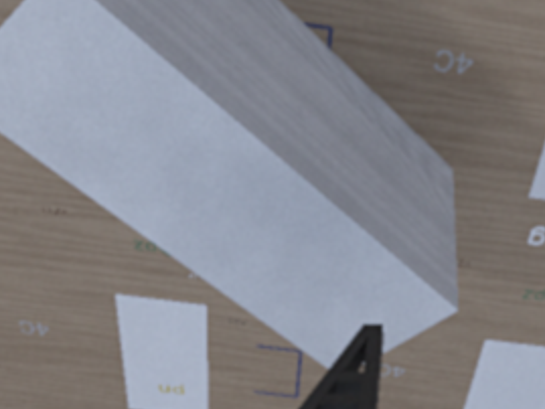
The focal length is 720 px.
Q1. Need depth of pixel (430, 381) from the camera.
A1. 32.2 cm.

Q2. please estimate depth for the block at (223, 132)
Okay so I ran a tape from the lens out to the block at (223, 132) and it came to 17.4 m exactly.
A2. I think there's been a mix-up: it looks like 17.4 cm, not 17.4 m.

